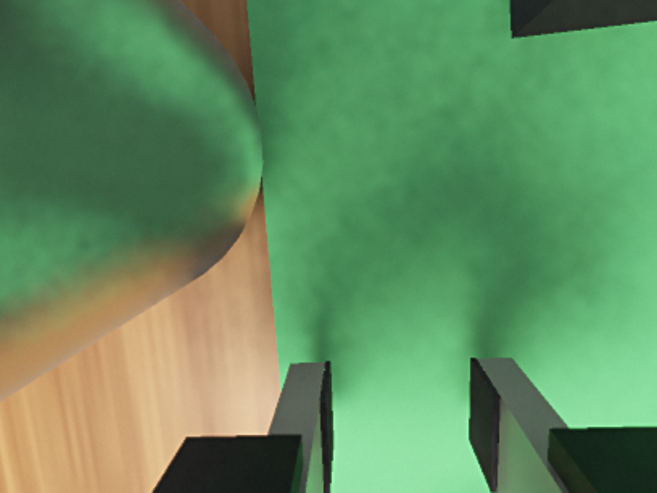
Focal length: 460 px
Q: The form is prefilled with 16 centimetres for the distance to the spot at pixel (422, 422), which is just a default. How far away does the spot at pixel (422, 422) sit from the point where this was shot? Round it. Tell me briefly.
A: Depth: 13 centimetres.
